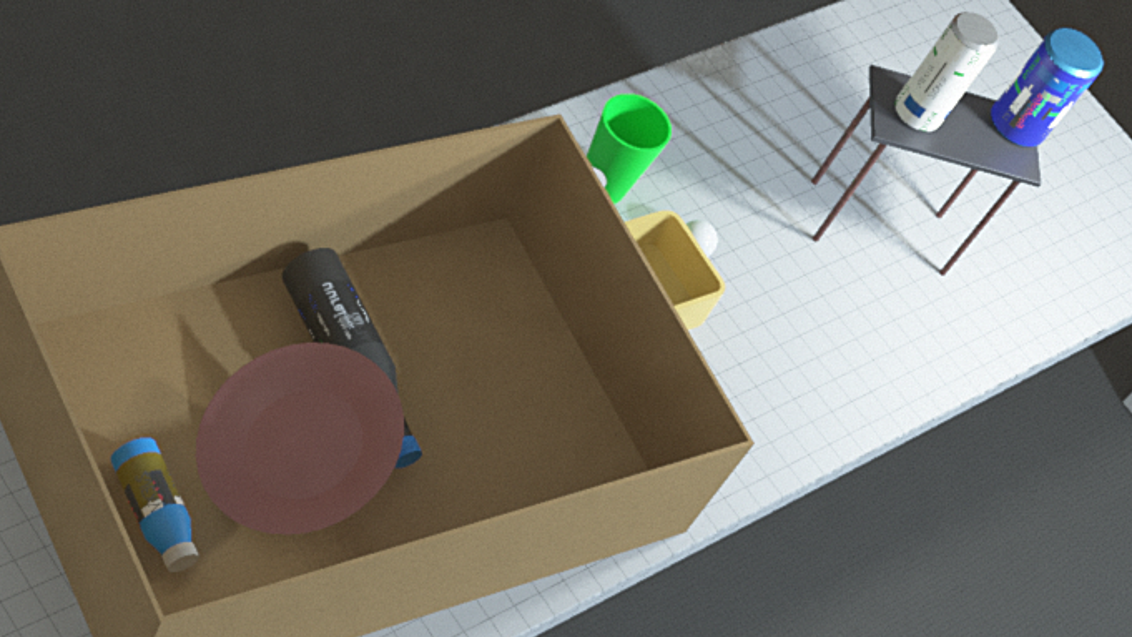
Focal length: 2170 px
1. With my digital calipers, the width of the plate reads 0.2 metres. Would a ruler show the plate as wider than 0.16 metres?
Yes.
